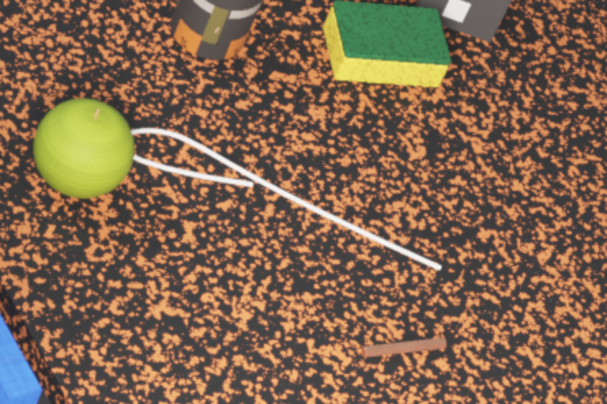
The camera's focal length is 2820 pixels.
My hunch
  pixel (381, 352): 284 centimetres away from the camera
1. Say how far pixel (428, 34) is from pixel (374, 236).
21 centimetres
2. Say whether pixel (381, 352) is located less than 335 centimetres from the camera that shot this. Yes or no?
yes
